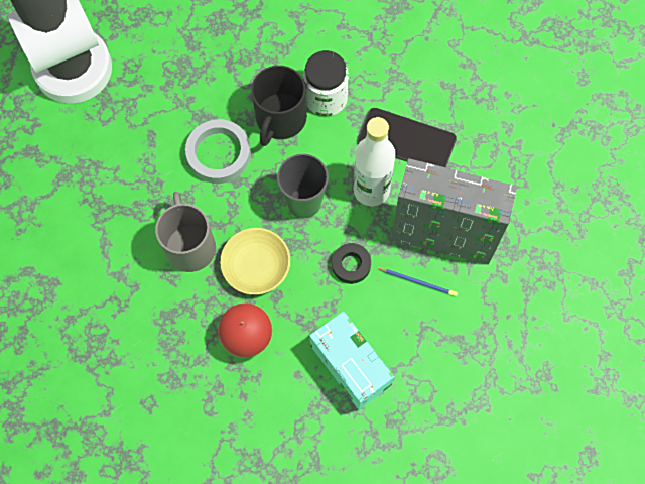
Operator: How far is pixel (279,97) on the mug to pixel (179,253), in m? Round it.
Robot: 0.3
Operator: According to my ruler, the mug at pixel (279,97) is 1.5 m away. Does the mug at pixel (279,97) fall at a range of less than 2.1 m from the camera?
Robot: yes
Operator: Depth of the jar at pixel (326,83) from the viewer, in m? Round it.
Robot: 1.4
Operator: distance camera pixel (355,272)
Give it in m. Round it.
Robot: 1.4
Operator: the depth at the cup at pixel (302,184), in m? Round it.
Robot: 1.4
